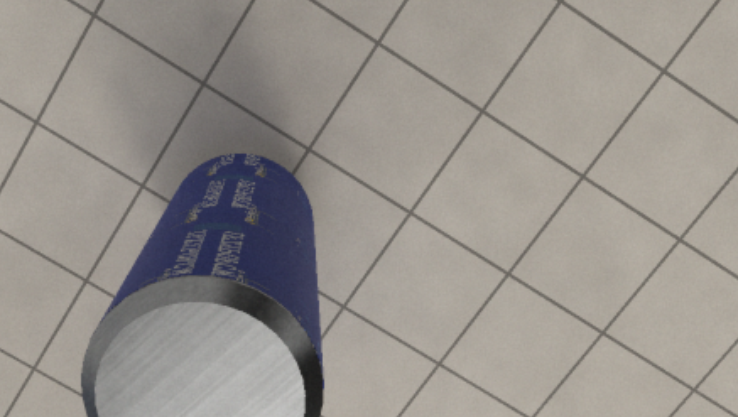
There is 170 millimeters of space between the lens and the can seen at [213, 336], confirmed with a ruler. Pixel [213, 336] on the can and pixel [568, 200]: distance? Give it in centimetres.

18.5 cm

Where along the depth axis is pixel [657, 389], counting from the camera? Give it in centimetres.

34.2 cm

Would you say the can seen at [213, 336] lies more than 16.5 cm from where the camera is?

yes

